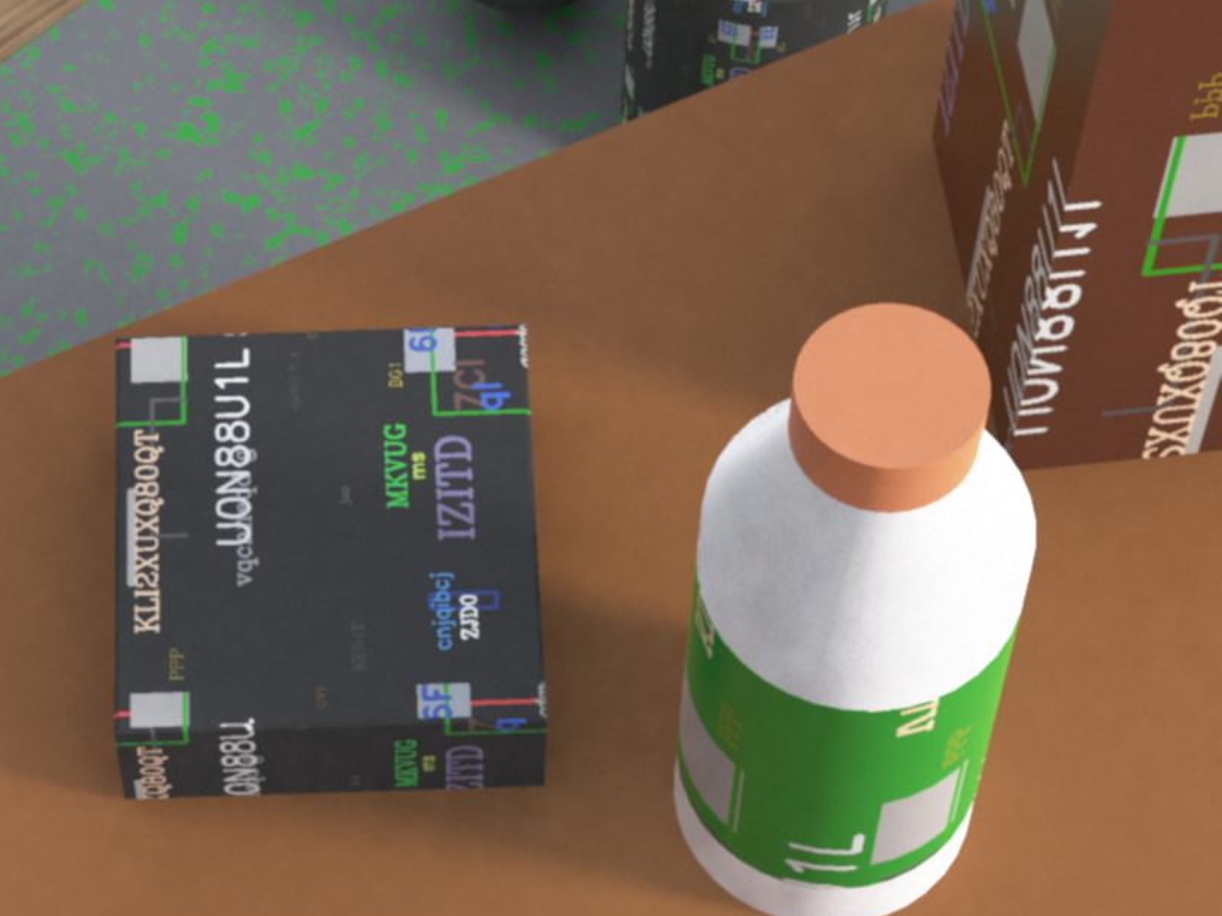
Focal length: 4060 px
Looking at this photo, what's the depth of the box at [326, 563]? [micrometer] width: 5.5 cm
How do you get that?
Actual span = 5.5 cm (your figure)
Endpoints: (115, 569), (537, 555)
Apparent span = sqrt((537 - 115)**2 + (569 - 555)**2) = 422 px
Depth = focal length * actual span / apparent span = 4060 * 5.5 / 422 = 52.9 cm
